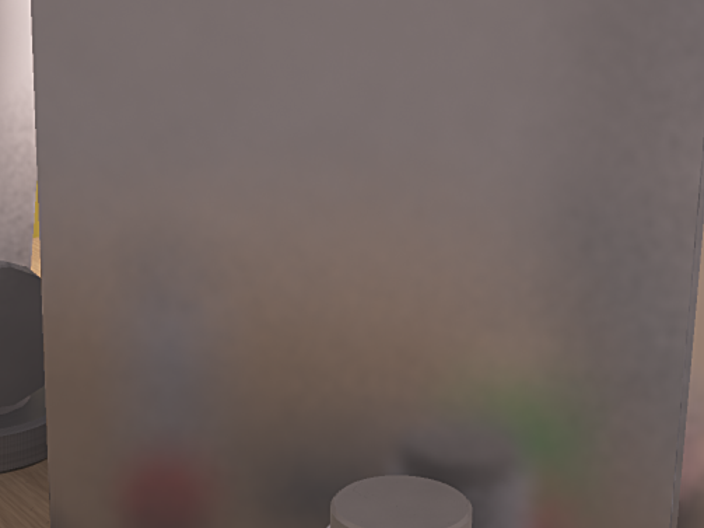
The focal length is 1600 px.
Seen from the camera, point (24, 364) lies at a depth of 1162 mm.
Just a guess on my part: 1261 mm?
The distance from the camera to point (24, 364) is 1162 mm.
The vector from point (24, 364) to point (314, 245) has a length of 374 mm.
